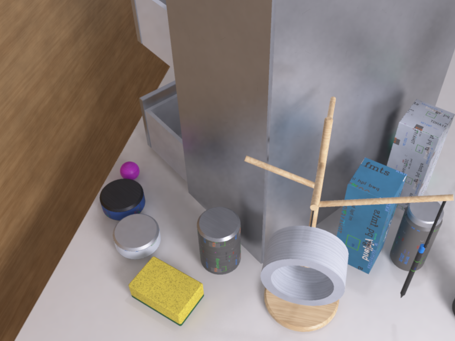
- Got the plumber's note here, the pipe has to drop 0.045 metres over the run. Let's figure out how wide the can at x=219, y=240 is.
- approx. 0.071 metres
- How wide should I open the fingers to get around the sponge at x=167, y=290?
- approx. 0.077 metres
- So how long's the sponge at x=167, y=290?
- approx. 0.114 metres
